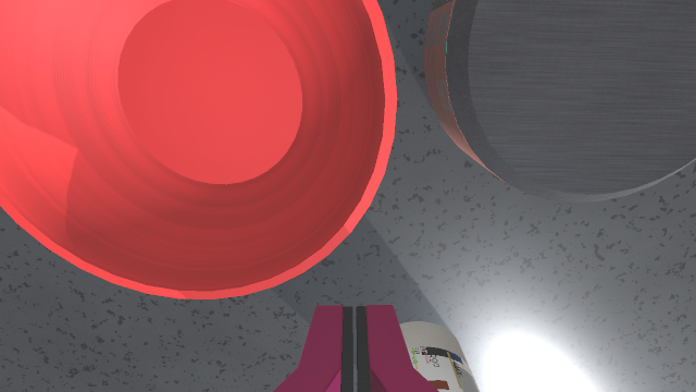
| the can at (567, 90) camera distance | 9 centimeters |
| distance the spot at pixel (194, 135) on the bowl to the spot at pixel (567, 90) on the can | 11.2 centimeters |
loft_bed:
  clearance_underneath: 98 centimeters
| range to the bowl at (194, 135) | 12.3 centimeters |
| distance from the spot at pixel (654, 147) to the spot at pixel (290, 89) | 10.4 centimeters |
